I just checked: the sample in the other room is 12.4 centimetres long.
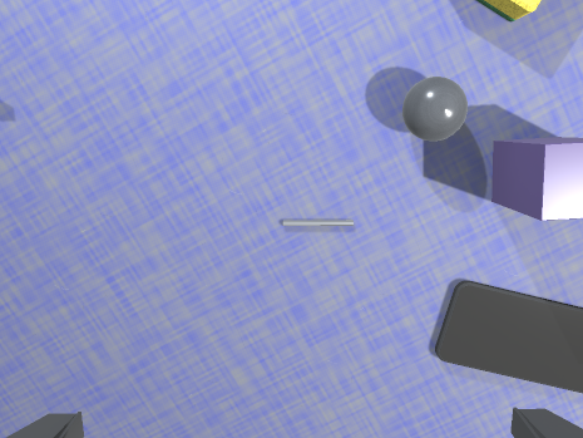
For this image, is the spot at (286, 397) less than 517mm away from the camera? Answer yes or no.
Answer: Yes
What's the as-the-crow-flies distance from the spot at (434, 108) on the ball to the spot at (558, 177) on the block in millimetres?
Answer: 84mm
